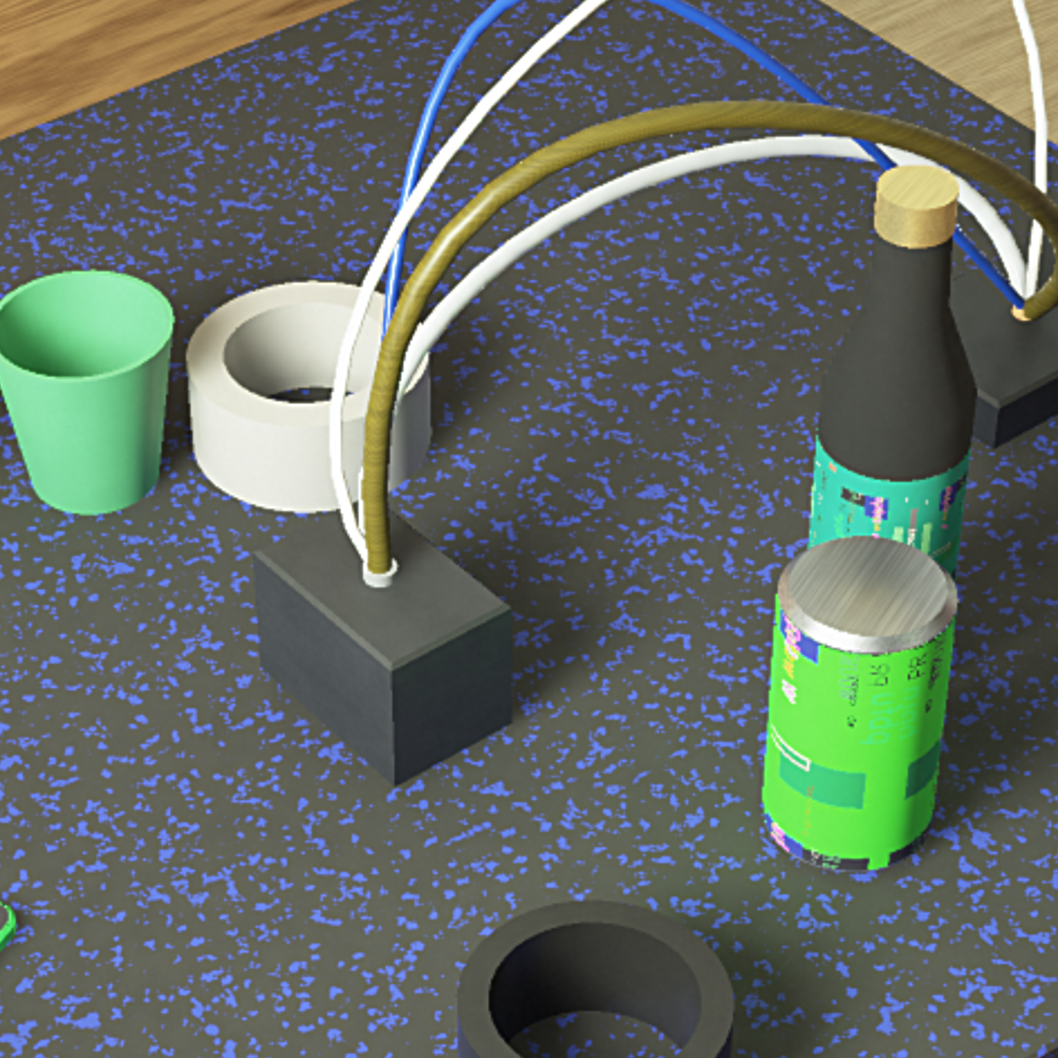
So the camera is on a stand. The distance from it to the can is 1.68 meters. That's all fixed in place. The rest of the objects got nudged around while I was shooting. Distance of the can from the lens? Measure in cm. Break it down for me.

Distance from the camera = 168.0 cm, as given
No estimate is needed, so the answer is 168.0 cm.
